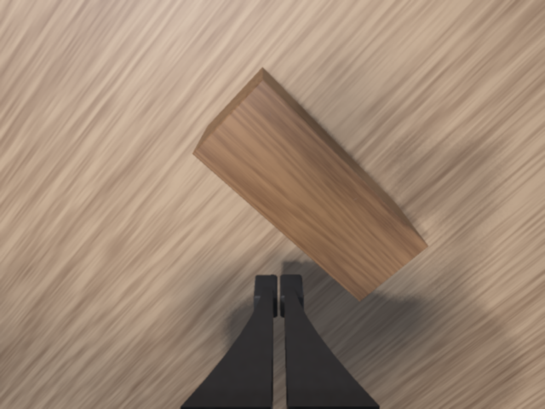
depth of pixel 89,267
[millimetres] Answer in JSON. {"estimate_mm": 227}
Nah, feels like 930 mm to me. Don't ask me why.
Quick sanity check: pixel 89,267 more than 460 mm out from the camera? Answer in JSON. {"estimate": false}
